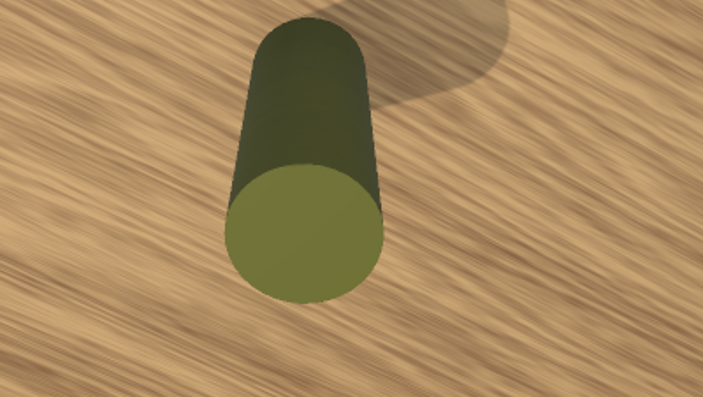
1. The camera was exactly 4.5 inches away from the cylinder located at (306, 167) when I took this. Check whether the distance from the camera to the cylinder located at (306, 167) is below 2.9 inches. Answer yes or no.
No
